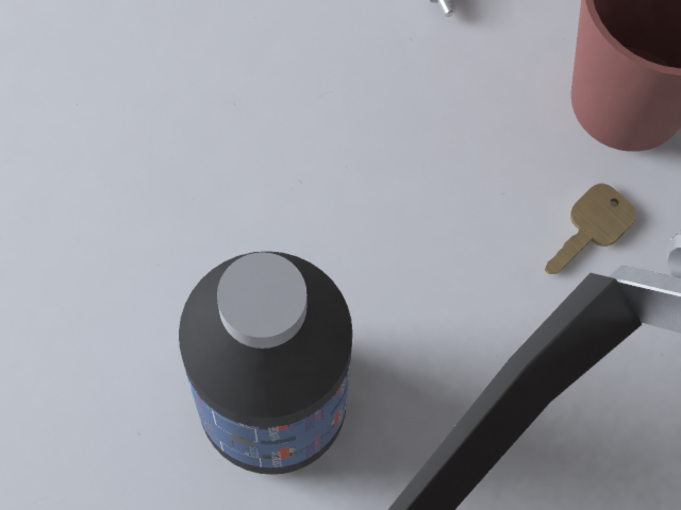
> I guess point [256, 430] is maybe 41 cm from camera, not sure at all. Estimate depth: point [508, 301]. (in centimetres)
approx. 65.9 cm
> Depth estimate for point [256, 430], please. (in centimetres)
approx. 55.5 cm
